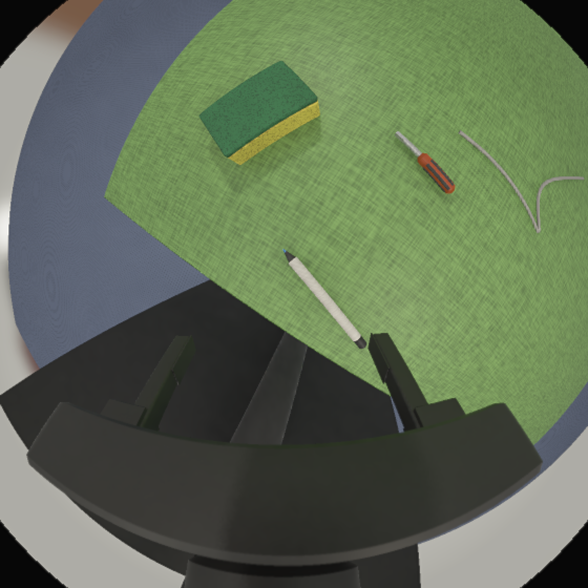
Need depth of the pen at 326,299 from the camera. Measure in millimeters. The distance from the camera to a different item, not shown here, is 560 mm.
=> 215
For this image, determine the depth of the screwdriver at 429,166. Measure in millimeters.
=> 160
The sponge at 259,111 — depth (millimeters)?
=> 153
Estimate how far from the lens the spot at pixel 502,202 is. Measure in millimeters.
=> 161
